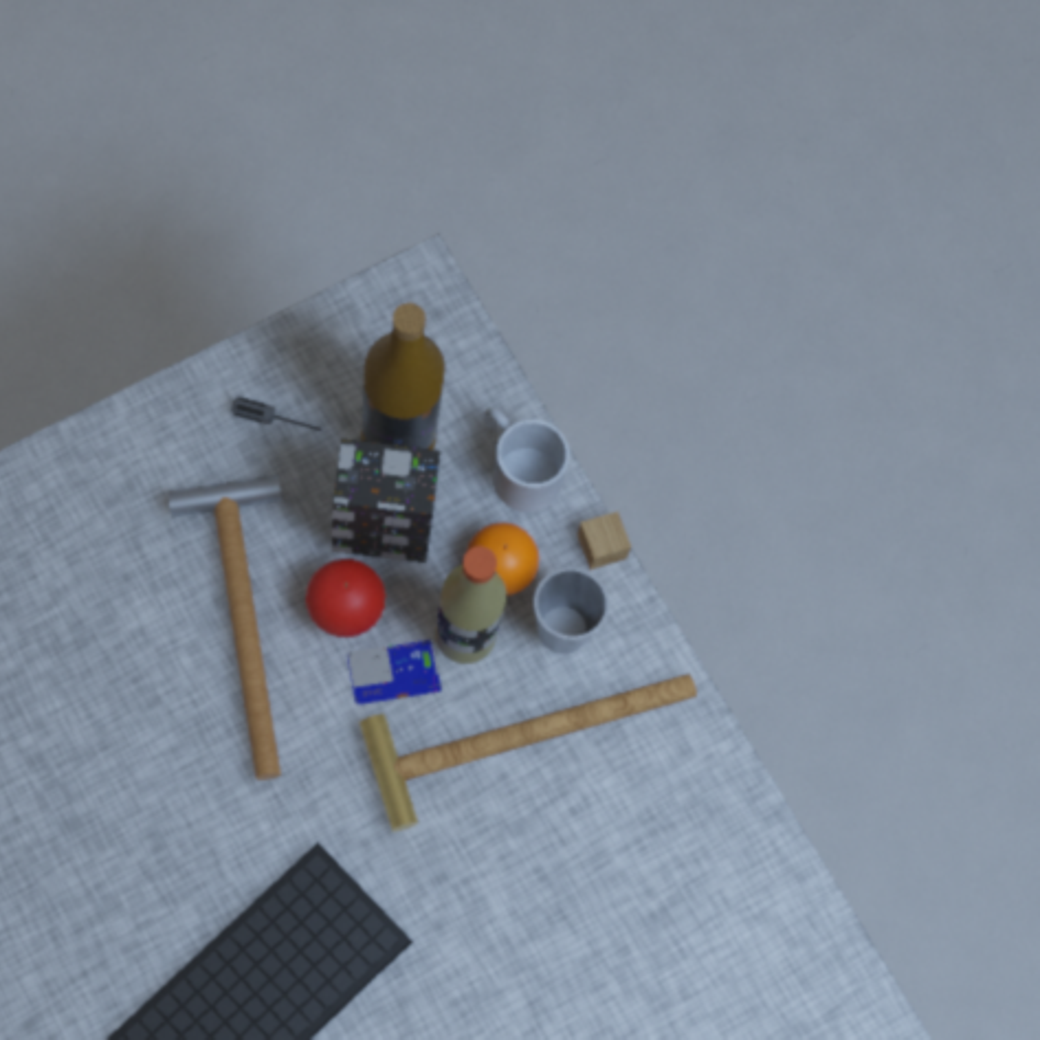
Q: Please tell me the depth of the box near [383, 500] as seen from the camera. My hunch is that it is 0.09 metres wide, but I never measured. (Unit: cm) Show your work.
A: Physical size ≈ 9.1 cm
Opposite edges: (336, 495), (432, 506)
Apparent size = √((432 − 336)² + (506 − 495)²) = 97 px
Focal length ≈ 2530 px
Distance = focal length × physical size ÷ apparent size = 2530 × 9.1 ÷ 97 = 237.4 cm
